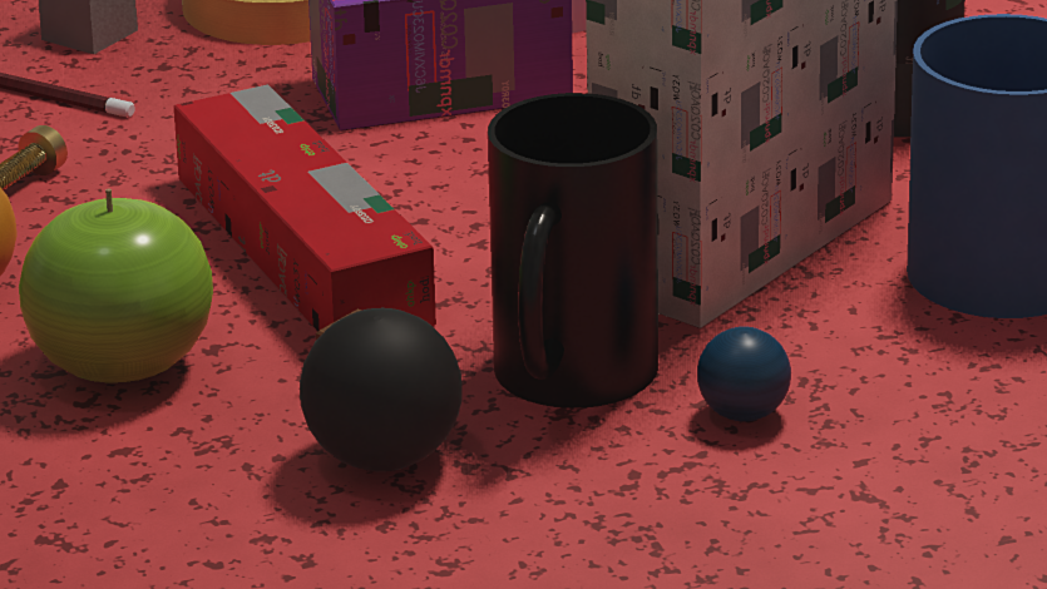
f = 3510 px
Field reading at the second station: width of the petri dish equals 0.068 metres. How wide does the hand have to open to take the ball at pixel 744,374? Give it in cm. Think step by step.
Distance: about 146.2 cm
Opposite edges: (710, 340), (776, 406)
Apparent size = sqrt((776 - 710)^2 + (406 - 340)^2) = 93 px
True size = distance * apparent size / focal length = 146.2 * 93 / 3510 = 3.9 cm
